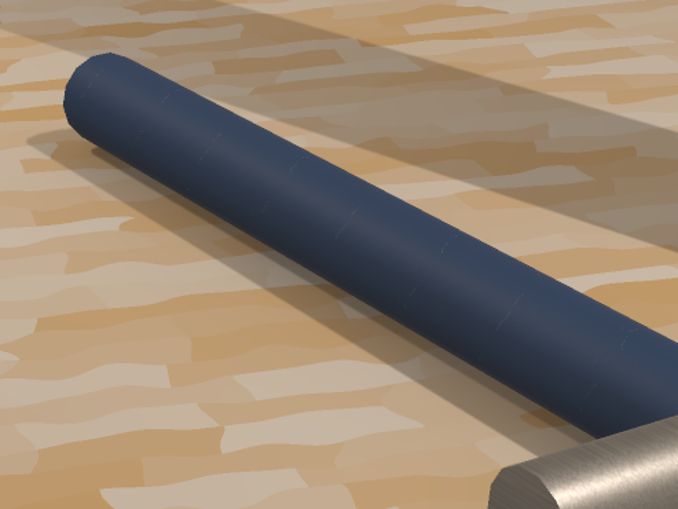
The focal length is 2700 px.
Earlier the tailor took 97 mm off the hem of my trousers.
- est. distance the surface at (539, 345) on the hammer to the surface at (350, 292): 79 mm
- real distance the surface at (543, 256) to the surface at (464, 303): 81 mm
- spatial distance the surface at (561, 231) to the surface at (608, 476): 189 mm
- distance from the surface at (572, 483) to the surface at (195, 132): 220 mm
